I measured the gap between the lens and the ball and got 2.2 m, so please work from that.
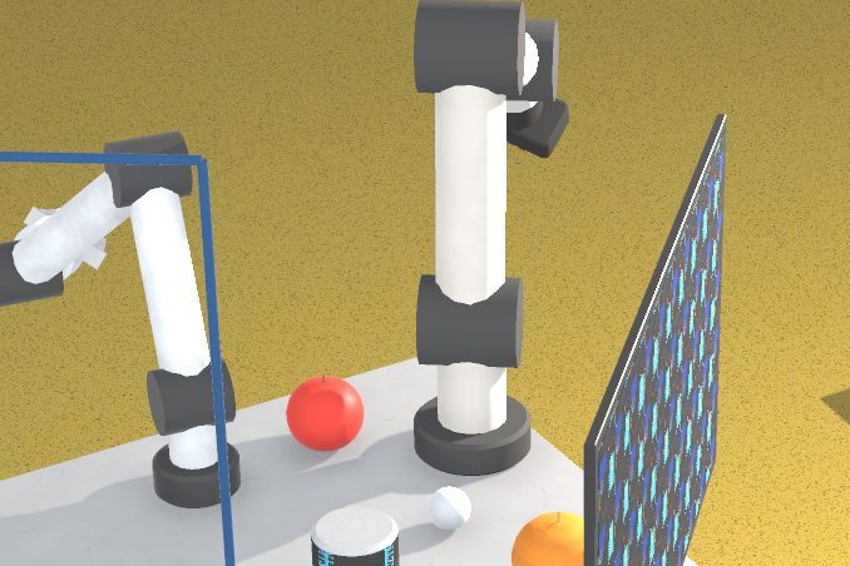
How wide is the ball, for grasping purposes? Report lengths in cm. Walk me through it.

Depth = 220.0 cm (your figure)
Endpoints: (428, 508), (469, 508)
Size in pixels = 469 − 428 = 41 px
Focal length ≈ 2610 px
True size = depth × size in pixels ÷ focal length = 220.0 × 41 ÷ 2610 = 3.5 cm
